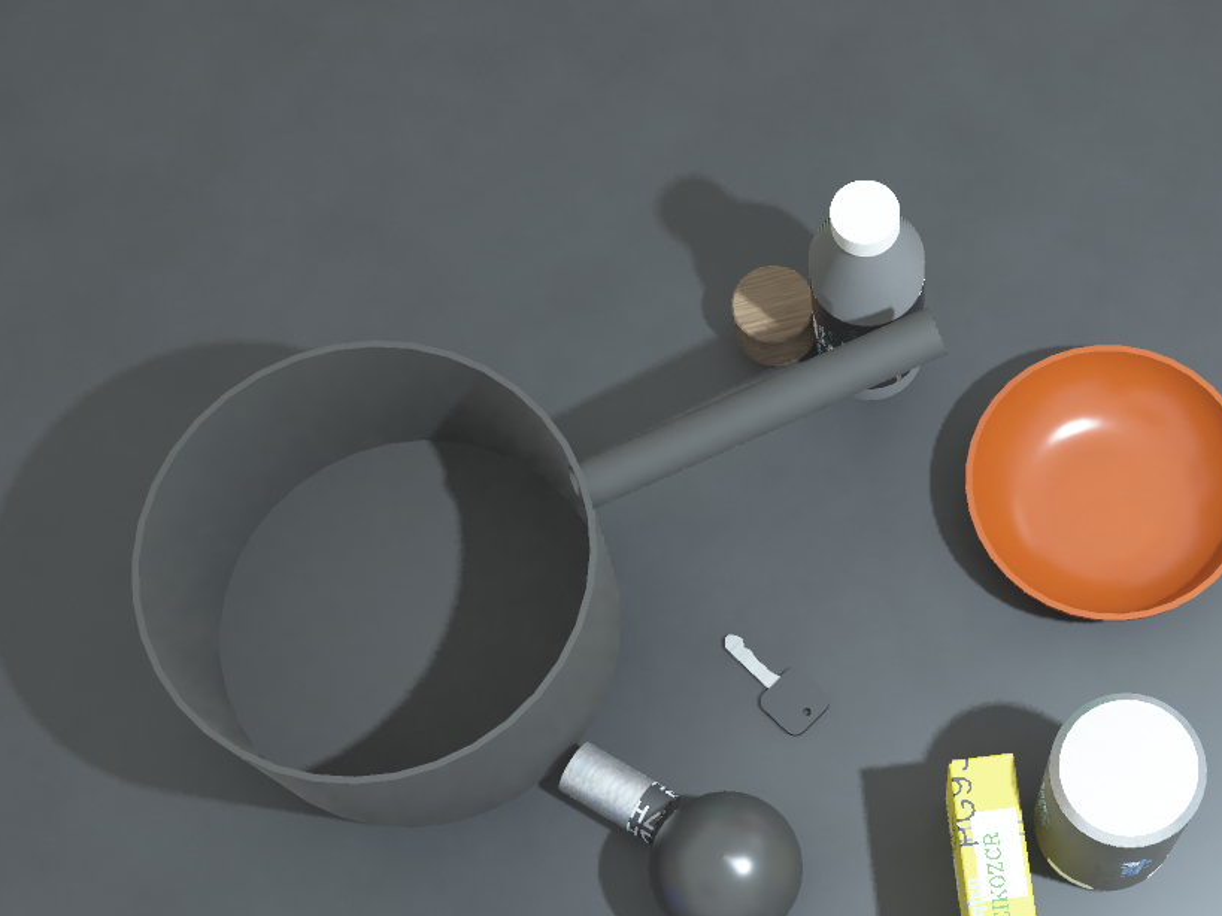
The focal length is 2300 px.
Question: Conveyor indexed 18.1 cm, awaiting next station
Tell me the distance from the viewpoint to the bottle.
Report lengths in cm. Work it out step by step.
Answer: True span ≈ 5.2 cm
Edge pixels: (808, 270), (924, 259)
Apparent span = √((924 - 808)² + (270 - 259)²) = 117 px
Depth = focal length × true span / apparent span = 2300 × 5.2 / 117 = 102.2 cm
